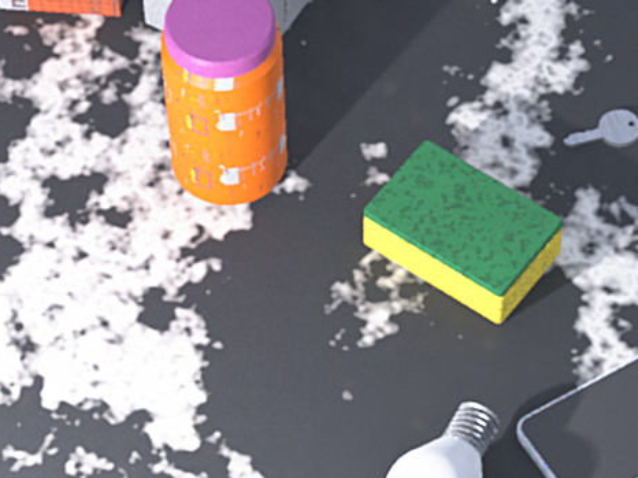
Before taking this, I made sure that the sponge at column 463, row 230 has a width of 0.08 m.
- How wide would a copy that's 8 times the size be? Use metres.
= 0.64
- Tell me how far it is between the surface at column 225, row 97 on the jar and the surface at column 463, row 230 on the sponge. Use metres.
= 0.18
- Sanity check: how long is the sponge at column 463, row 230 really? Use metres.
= 0.12
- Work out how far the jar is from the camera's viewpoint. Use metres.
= 2.18
